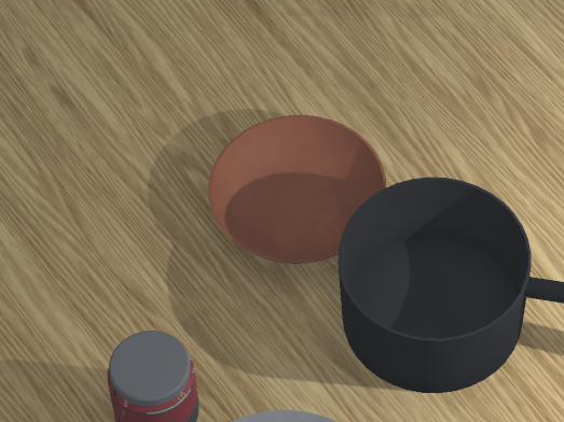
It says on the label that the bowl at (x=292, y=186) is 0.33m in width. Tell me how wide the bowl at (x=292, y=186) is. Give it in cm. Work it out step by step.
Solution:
Physical size: about 33.0 cm (from the question)
There's nothing to calculate: the width is 33.0 cm.
